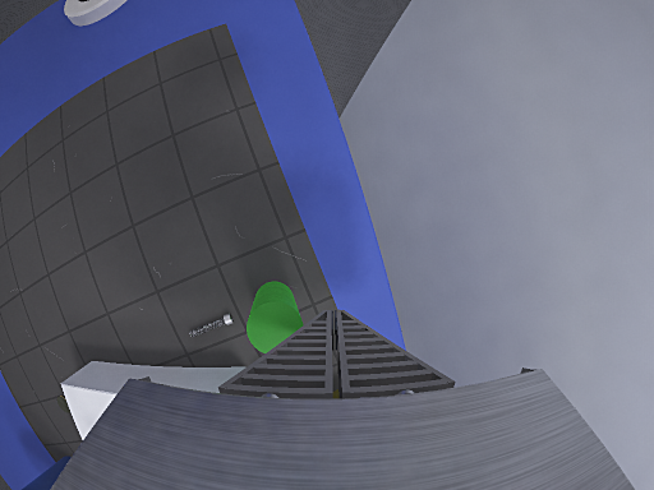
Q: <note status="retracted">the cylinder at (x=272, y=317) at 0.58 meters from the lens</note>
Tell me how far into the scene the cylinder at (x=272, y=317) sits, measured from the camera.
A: 0.131 meters
